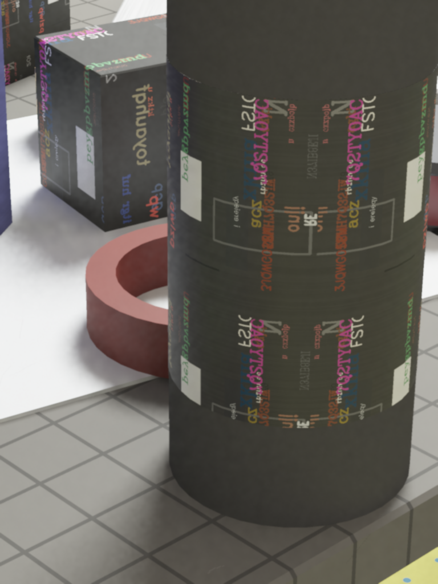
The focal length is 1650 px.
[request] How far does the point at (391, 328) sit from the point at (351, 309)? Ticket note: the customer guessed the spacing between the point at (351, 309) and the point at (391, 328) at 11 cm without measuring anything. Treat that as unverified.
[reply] ~2.1 cm.
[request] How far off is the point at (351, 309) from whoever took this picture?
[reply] ~53.2 cm.
